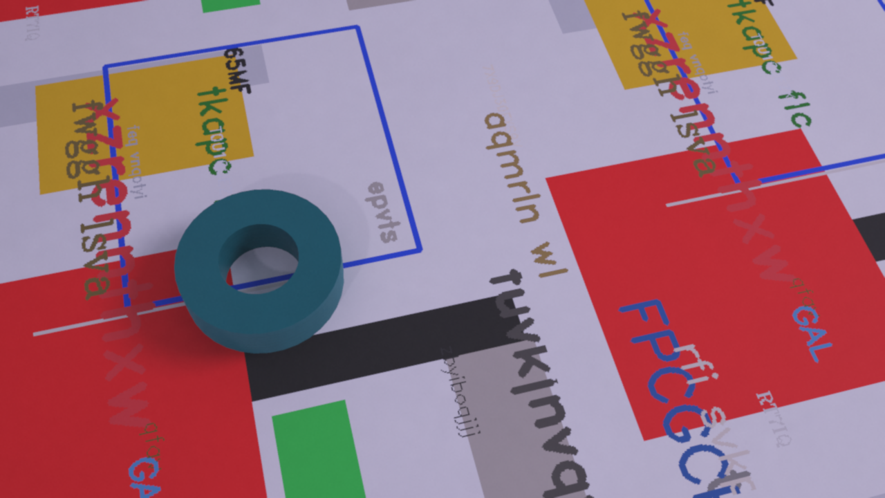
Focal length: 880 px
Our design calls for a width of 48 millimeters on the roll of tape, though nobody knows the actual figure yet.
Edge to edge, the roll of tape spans 65 millimeters.
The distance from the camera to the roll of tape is 361 millimeters.
